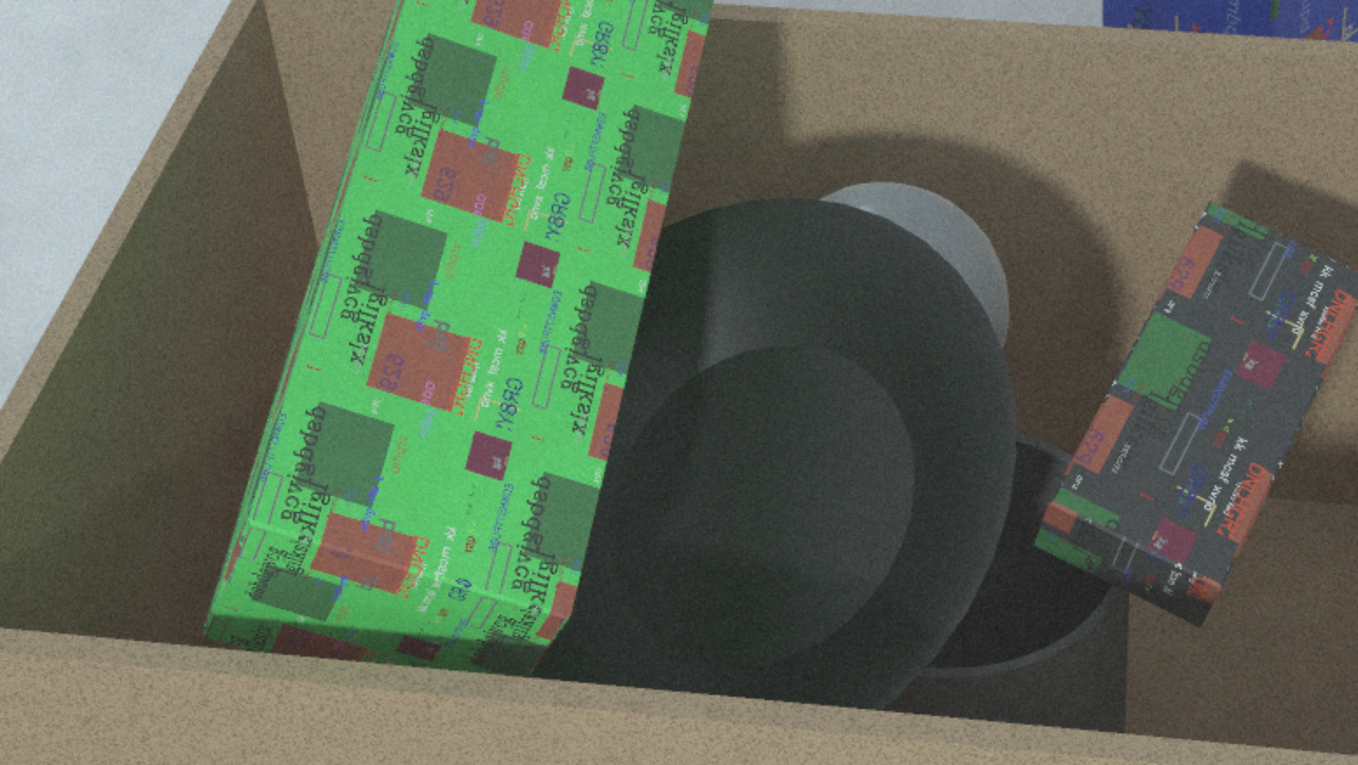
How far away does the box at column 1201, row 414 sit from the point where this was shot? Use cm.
70.5 centimetres.

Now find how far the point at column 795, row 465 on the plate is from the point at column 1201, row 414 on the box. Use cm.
10.2 centimetres.

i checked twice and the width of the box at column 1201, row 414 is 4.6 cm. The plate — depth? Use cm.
71.1 centimetres.

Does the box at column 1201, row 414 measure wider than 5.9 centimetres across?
No.

